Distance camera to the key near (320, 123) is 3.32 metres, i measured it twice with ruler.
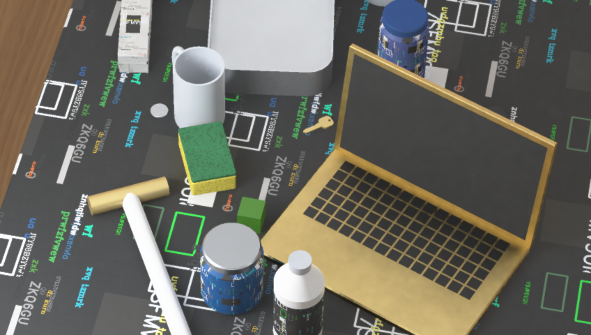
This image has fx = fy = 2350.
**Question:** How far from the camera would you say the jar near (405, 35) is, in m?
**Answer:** Depth: 3.24 metres.

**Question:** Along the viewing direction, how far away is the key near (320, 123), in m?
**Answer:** That's 3.32 metres.

